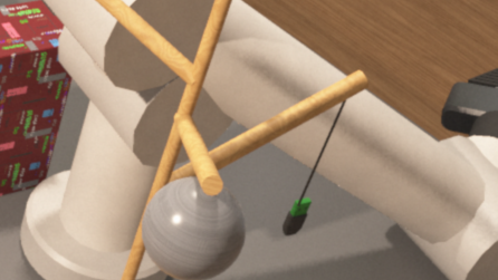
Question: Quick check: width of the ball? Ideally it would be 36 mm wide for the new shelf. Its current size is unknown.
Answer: 55 mm

